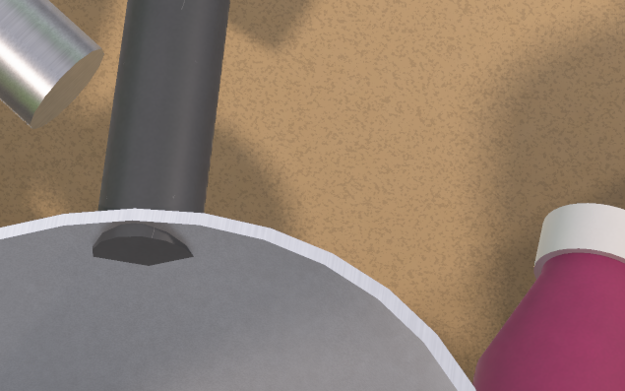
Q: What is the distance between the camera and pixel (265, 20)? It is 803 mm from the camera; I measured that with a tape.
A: 803 mm.
